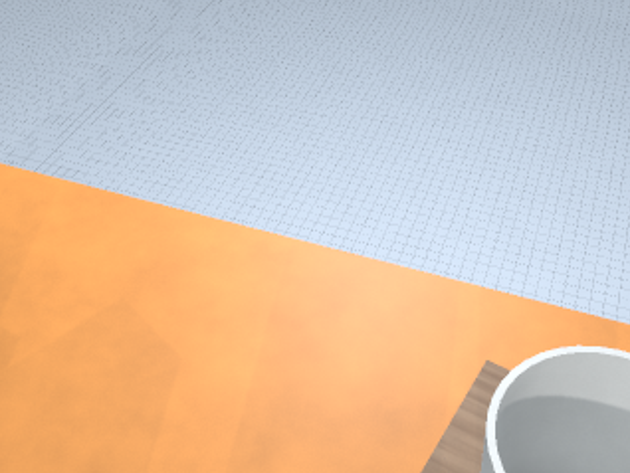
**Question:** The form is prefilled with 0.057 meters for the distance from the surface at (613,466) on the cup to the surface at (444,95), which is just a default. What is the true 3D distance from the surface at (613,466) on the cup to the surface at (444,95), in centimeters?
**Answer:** ~164.6 cm

